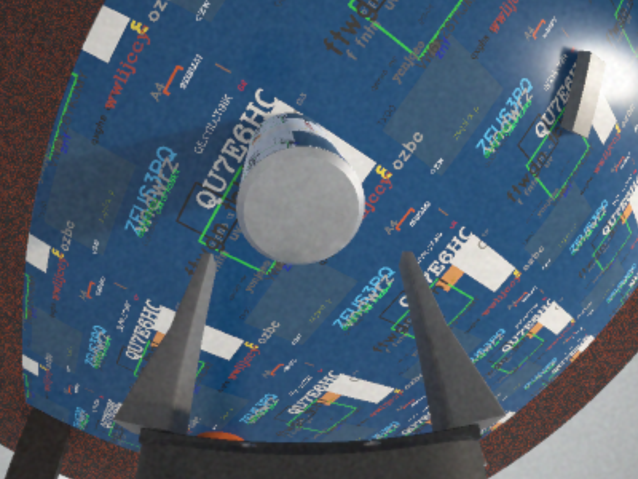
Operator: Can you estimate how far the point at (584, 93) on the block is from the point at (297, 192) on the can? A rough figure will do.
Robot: Roughly 0.33m.
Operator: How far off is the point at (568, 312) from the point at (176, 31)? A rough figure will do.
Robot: I'd say 0.66m.
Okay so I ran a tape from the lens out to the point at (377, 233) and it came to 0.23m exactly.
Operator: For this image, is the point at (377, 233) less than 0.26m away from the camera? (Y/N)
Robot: Y
